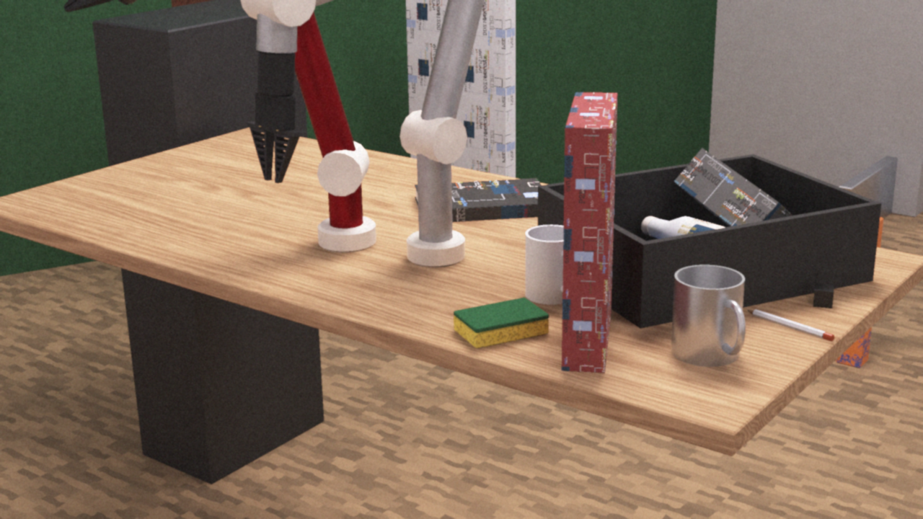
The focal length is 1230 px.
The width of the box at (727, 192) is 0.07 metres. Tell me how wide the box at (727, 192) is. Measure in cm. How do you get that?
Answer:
Real size = 7.0 cm (from the question)
Answer: 7.0 cm
